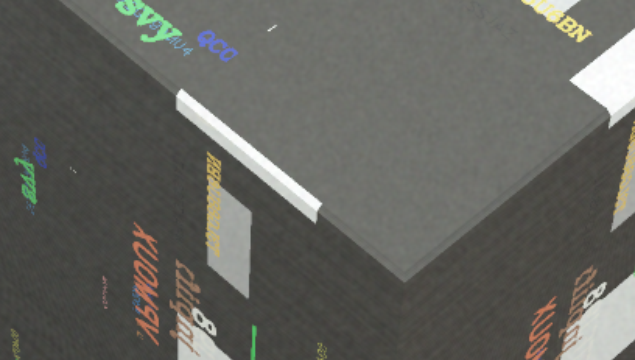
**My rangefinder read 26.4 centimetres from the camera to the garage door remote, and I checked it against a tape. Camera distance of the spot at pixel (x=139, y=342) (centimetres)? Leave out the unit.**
36.5

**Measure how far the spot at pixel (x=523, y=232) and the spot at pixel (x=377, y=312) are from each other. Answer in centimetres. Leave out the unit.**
2.3

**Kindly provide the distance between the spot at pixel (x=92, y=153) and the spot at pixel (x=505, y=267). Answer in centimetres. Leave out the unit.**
6.1

